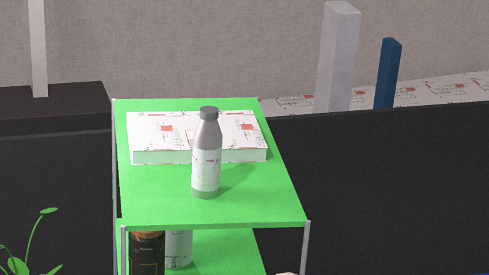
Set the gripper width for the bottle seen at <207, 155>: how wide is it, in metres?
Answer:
Approximately 0.05 m
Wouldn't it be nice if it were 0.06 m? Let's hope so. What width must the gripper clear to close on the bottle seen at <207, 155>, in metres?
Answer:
Approximately 0.05 m
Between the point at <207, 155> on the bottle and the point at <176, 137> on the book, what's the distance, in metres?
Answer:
Approximately 0.19 m
